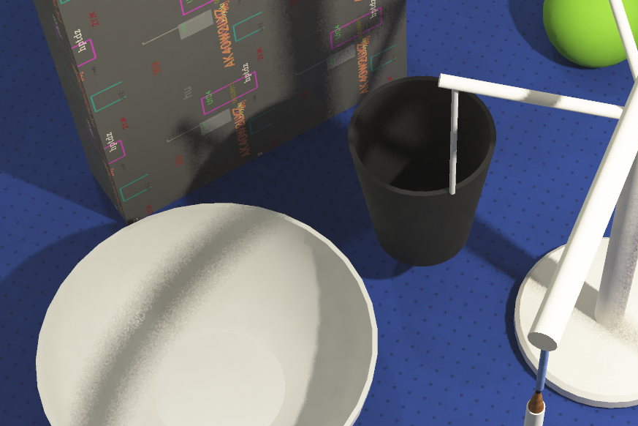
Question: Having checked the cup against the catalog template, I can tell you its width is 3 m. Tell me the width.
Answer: Roughly 3 inches. The 3 m figure must have the wrong number or unit.

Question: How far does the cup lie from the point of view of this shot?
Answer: 36 inches

